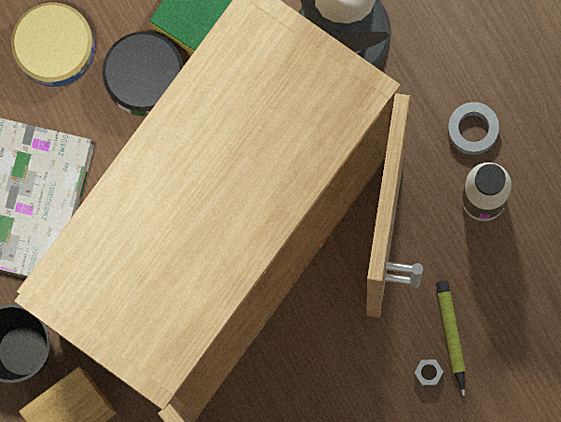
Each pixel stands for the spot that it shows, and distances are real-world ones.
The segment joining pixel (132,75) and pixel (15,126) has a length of 0.4 ft.
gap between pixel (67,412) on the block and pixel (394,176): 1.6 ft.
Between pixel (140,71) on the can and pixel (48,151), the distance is 0.4 ft.
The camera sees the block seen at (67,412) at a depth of 8.1 ft.
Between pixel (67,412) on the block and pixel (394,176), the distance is 1.6 ft.
